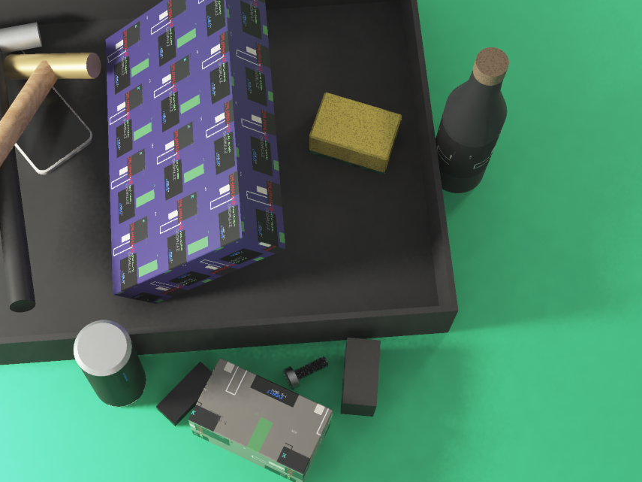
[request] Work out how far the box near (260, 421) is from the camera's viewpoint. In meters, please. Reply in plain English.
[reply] Close to 1.119m.
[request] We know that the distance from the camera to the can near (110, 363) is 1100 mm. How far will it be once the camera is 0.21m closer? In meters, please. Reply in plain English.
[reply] That would be 0.89m.
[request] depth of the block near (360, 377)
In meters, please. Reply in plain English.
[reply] That's 1.196m.
